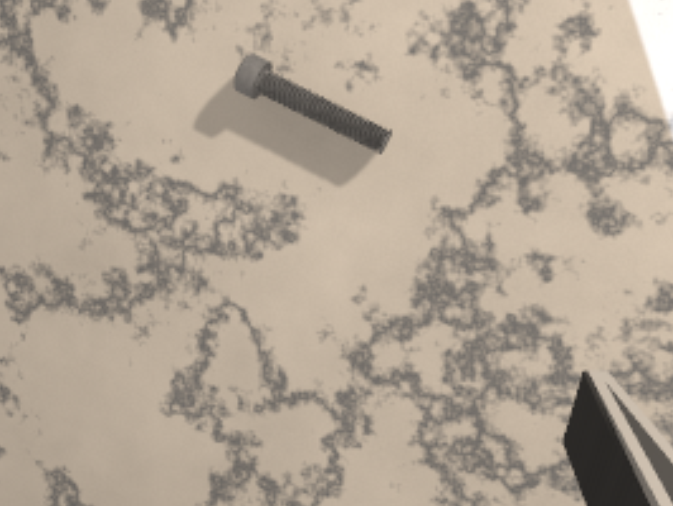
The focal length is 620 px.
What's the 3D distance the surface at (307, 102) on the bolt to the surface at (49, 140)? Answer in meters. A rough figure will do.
0.1 meters.
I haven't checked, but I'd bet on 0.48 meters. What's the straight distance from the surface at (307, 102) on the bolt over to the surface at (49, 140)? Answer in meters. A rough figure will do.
0.1 meters.
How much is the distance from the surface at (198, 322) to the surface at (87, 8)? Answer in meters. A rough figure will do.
0.11 meters.
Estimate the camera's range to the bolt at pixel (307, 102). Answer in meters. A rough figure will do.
0.18 meters.
